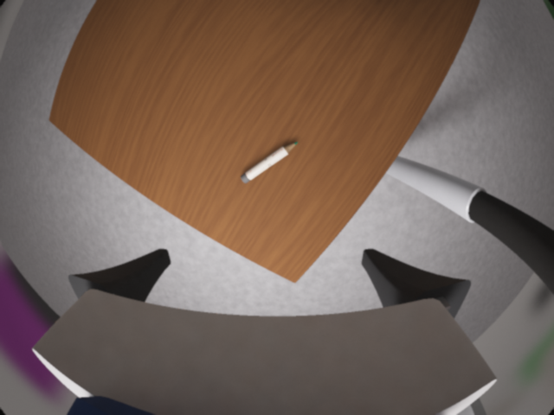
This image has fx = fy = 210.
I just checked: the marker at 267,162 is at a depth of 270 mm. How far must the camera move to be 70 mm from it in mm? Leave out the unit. 200
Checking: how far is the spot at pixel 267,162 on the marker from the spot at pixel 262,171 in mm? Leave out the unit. 15
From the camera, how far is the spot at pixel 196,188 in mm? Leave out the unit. 298
